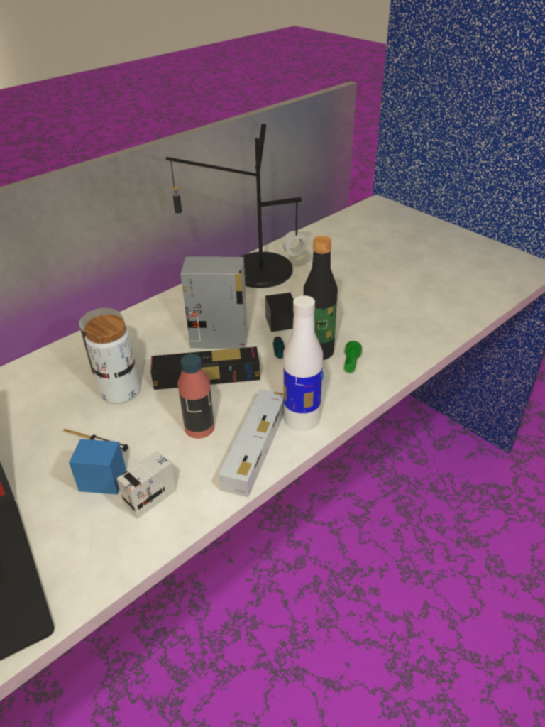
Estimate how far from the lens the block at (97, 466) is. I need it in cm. About 85.2cm.
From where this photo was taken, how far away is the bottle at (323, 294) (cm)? I'd estimate 103.1cm.
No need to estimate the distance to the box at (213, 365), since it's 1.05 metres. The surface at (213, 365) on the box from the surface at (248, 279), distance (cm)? I get 32.9cm.
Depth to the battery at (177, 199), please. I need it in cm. The depth is 117.5cm.
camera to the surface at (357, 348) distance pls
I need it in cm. 110.7cm from the camera.
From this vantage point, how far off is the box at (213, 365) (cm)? That's 105cm.
